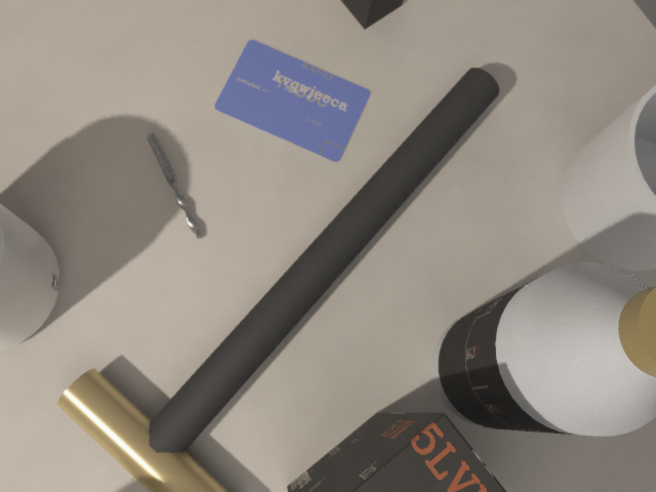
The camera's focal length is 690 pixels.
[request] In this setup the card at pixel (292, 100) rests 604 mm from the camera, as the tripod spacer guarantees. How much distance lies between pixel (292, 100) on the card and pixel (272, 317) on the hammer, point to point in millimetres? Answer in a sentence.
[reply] The distance from pixel (292, 100) on the card to pixel (272, 317) on the hammer is 197 mm.
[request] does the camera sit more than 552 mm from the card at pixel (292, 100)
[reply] Yes
